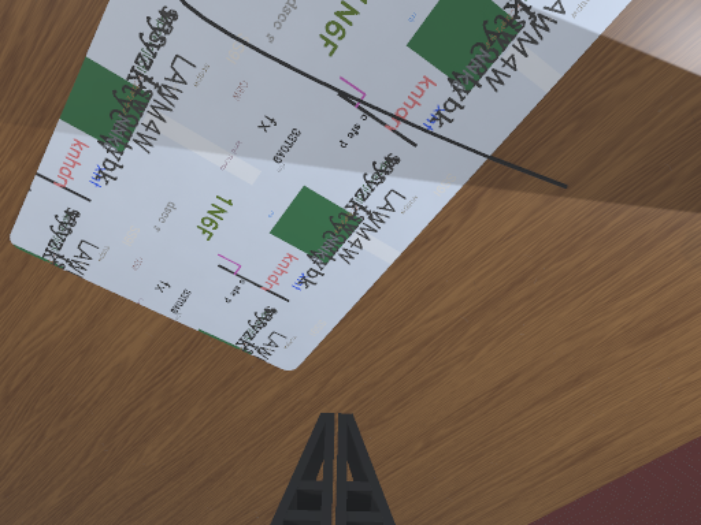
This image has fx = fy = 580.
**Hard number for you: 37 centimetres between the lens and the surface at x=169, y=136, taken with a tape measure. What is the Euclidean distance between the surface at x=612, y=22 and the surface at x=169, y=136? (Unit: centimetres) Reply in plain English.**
I get 27.6 centimetres.

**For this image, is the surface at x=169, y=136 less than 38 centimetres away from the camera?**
Yes

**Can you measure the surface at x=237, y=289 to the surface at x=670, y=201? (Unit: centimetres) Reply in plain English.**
Straight line: 32 centimetres.

